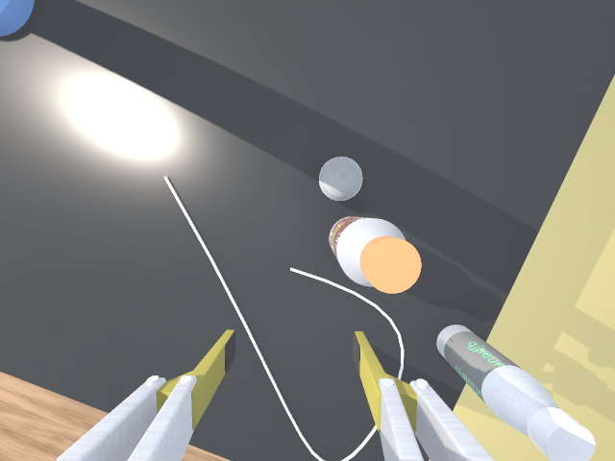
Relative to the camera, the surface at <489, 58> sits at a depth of 239mm.
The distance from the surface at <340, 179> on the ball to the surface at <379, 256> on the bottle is 106mm.
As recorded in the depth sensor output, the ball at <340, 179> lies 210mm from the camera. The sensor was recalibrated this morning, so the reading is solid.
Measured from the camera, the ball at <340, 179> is 210mm away.
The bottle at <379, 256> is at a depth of 124mm.
